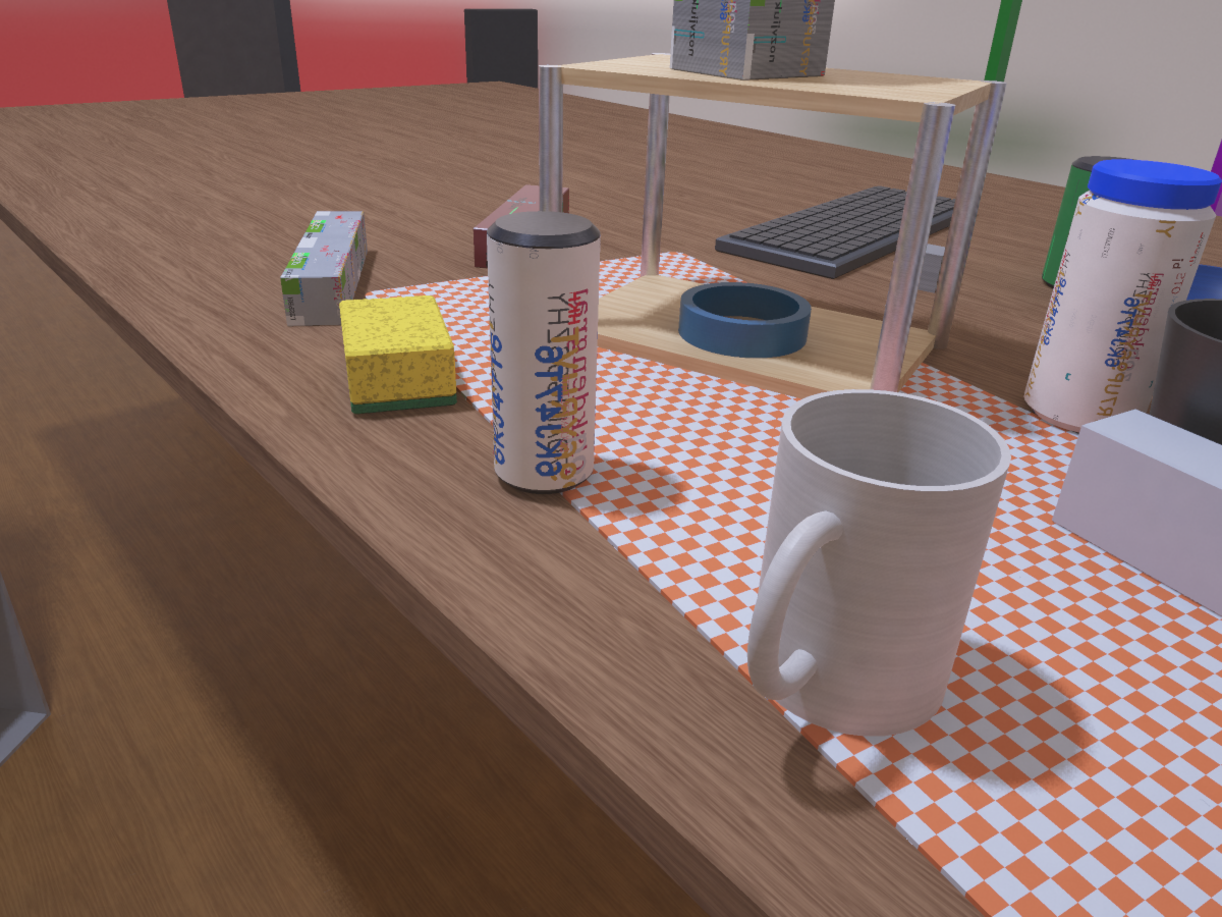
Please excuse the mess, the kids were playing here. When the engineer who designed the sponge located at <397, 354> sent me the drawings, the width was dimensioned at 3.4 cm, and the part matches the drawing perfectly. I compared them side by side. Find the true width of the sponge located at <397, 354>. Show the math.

Real size = 3.4 cm (given)
Answer: 3.4 cm
